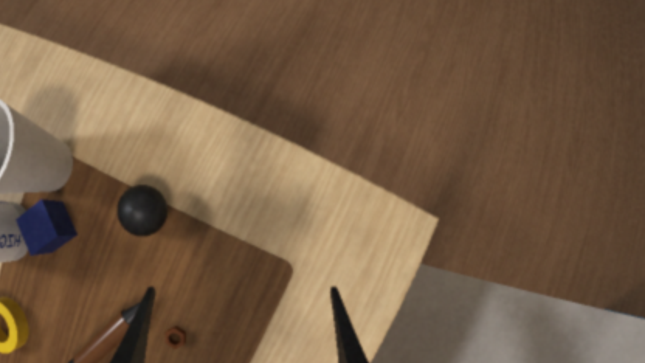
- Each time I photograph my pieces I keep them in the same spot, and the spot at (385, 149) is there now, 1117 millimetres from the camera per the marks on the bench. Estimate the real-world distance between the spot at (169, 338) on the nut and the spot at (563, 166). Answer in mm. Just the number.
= 1584
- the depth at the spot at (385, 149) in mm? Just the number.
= 1117
